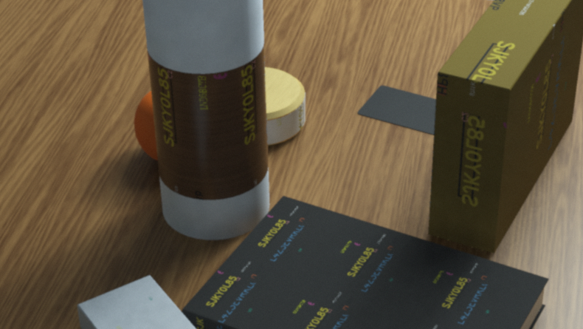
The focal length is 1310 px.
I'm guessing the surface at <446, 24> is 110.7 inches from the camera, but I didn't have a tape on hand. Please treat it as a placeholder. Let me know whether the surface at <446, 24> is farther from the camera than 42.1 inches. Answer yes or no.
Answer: yes
